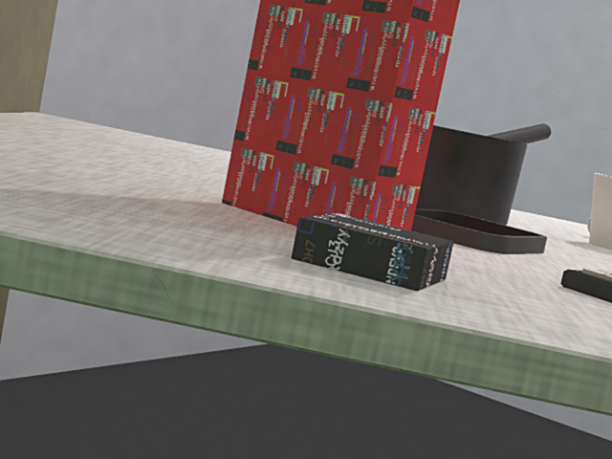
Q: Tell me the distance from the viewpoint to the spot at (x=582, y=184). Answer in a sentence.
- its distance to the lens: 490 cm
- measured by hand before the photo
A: That's 490 cm.
